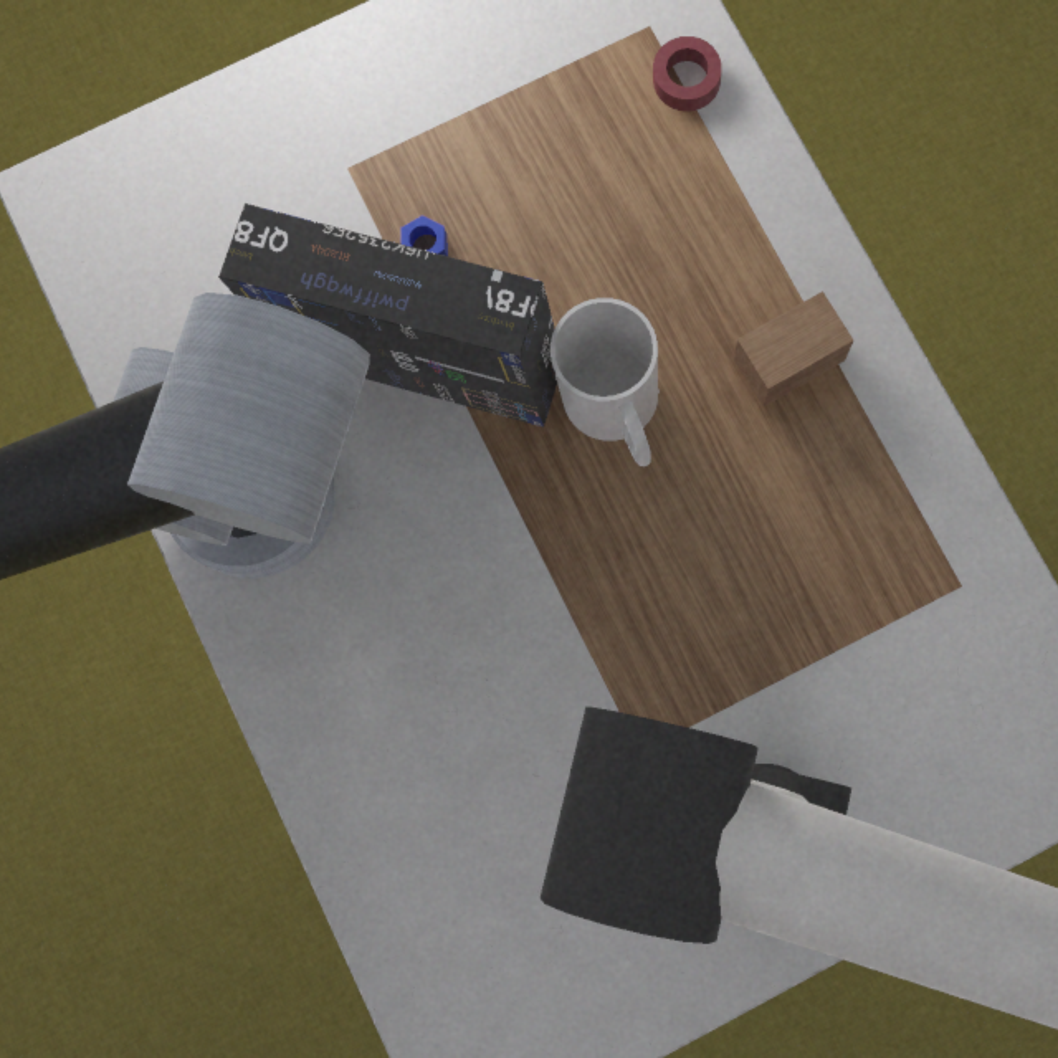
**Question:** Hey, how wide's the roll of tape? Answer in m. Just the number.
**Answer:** 0.05

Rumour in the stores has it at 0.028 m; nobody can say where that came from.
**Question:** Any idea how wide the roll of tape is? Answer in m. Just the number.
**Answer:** 0.05

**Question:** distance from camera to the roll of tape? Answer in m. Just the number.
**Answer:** 1.026

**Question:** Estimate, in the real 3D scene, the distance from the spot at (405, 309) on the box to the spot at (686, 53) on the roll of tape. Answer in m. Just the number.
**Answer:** 0.355

